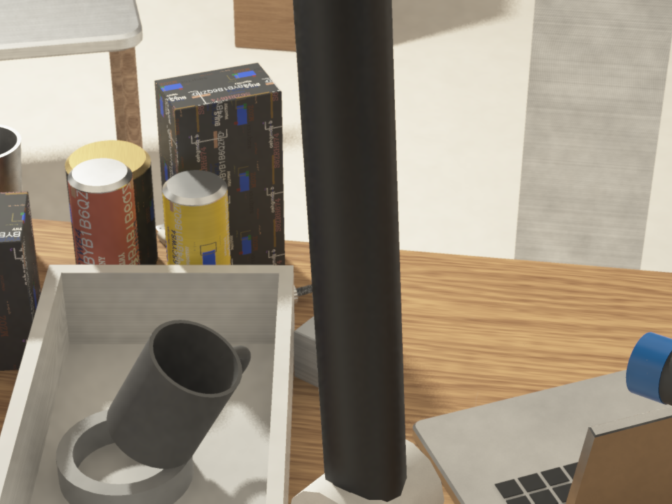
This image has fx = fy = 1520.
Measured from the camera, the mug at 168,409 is 1061 mm away.
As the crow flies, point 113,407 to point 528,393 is 342 mm.
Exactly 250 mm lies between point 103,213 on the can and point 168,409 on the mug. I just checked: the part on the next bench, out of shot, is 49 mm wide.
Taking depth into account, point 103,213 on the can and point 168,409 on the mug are 250 mm apart.
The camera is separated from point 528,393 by 1243 mm.
